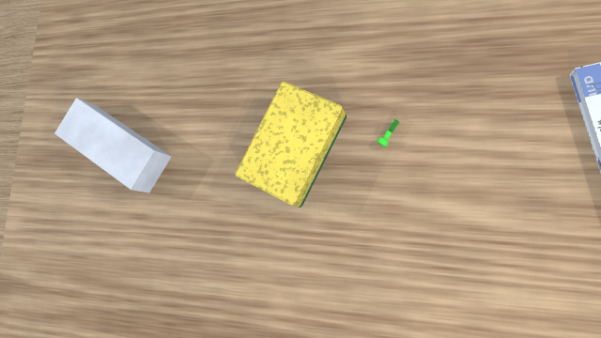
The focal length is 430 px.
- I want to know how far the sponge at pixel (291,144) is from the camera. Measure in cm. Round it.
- About 37 centimeters from the camera.
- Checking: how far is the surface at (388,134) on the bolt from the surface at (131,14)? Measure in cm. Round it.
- It comes to 31 centimeters.
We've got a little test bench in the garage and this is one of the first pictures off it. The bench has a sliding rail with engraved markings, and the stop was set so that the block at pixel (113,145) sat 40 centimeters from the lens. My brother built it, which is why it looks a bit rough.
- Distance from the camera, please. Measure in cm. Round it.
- That's given as 40 centimeters.
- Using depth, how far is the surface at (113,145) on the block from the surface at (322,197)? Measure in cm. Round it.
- It comes to 20 centimeters.
